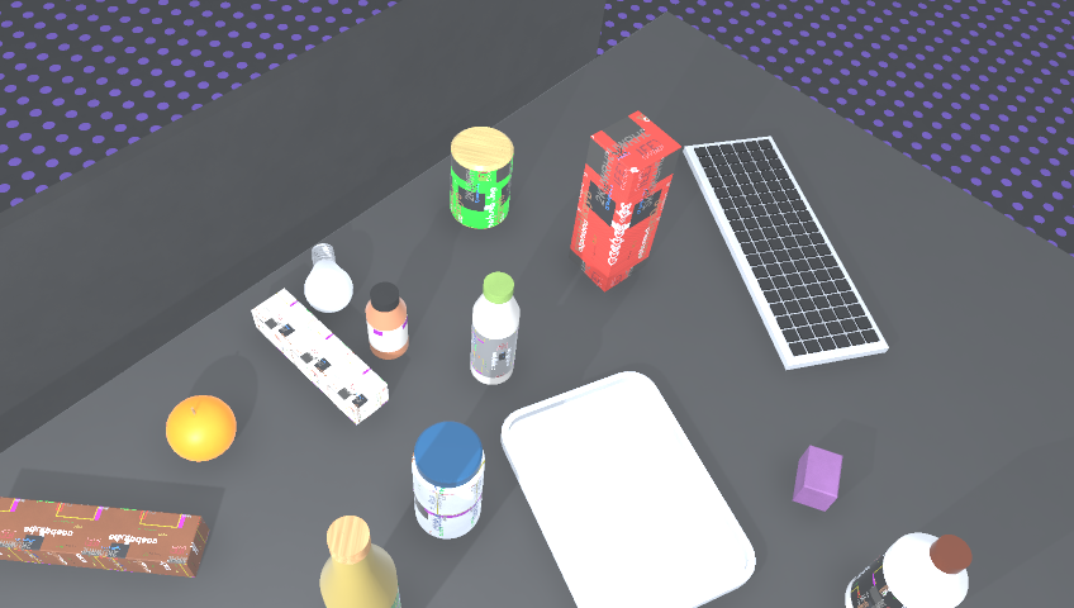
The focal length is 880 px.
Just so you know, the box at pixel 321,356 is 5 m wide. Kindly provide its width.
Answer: That 5 m doesn't fit this picture. I'd estimate 5 cm.
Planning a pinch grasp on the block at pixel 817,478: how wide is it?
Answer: 4.2 cm
